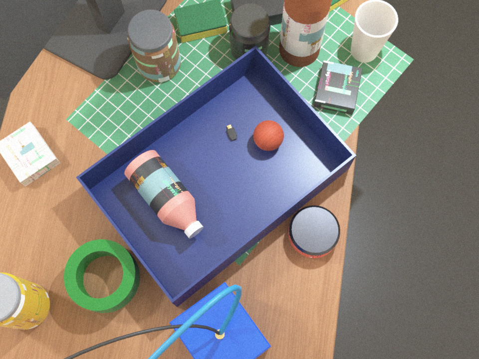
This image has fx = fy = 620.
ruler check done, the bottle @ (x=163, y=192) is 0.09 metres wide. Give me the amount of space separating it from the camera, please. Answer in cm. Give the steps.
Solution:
Real size ~ 9.0 cm (as stated)
Edge pixels: (151, 208), (182, 183)
Size in pixels = sqrt((182 - 151)**2 + (208 - 183)**2) = 40 px
Depth = focal length * real size / size in pixels = 620 * 9.0 / 40 = 139.5 cm
